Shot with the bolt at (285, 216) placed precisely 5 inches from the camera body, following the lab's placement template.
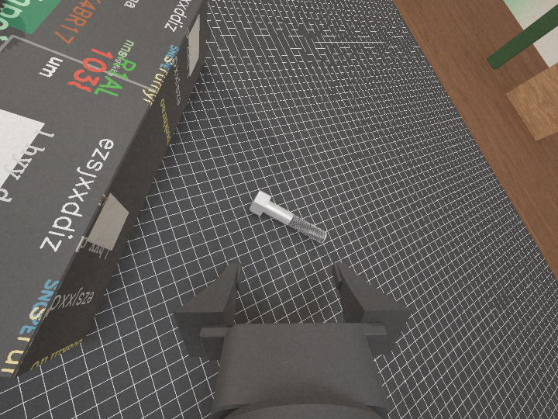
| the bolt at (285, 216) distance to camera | 5 inches. |
